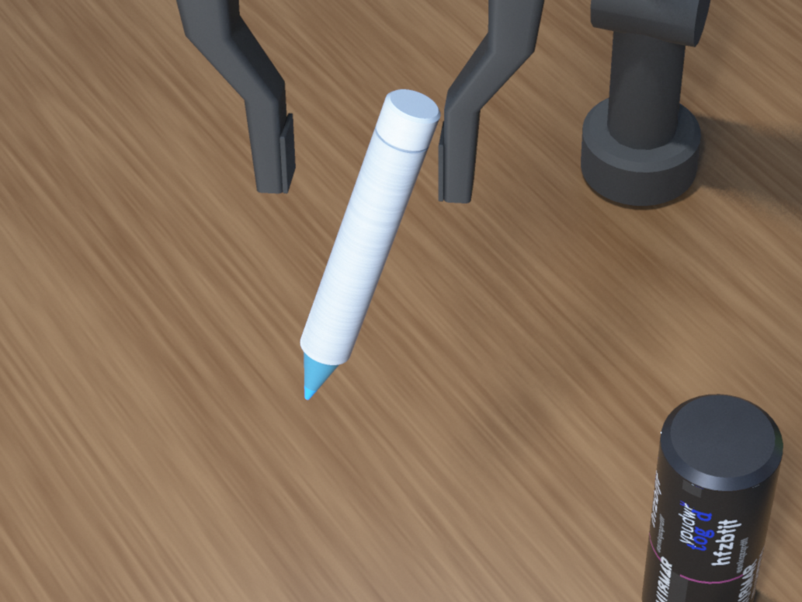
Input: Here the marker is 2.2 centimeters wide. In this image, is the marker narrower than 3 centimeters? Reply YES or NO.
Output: YES
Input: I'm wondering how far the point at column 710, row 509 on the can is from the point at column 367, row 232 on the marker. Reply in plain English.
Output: It comes to 40.6 centimeters.
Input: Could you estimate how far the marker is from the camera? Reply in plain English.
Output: The depth is 72.4 centimeters.
